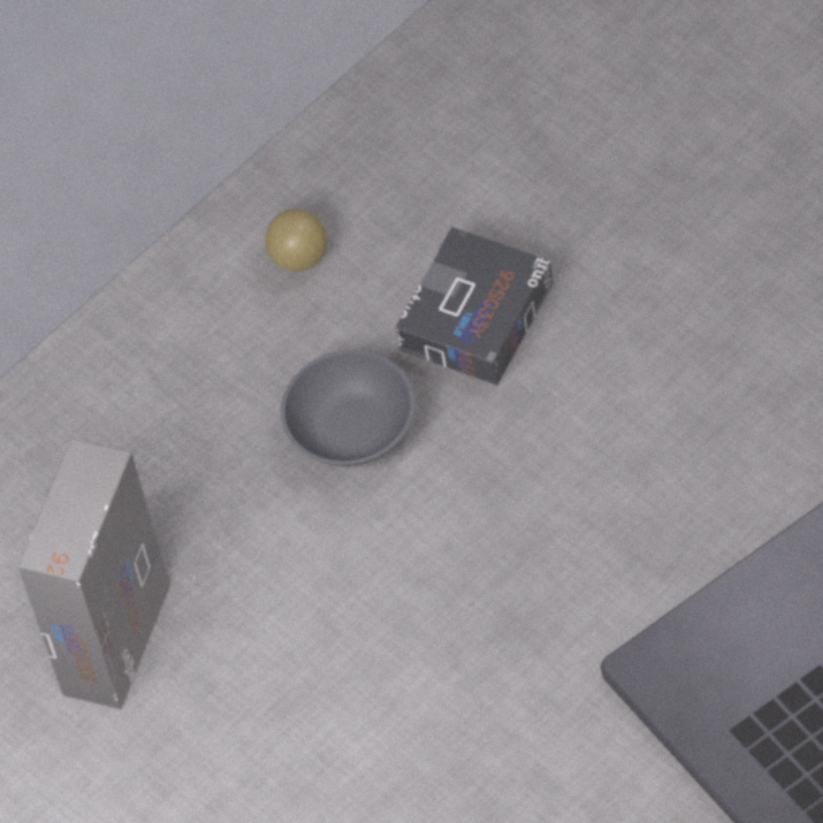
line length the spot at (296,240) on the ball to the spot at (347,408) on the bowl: 0.4 feet
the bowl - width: 0.3 feet
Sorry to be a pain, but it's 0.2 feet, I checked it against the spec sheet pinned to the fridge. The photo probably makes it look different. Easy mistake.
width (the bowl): 0.2 feet
